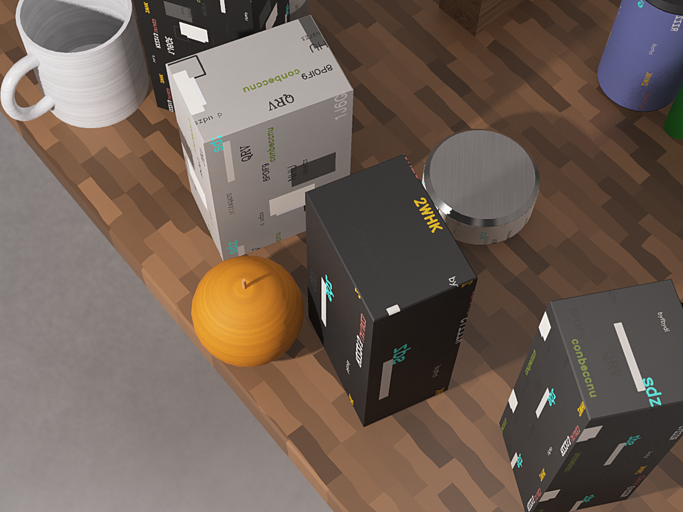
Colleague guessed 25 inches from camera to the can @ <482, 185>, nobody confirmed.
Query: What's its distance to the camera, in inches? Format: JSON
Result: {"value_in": 30.9}
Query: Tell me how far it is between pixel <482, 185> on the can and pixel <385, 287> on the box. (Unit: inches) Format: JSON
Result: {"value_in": 8.5}
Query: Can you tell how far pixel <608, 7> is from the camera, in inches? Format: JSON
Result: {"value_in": 35.9}
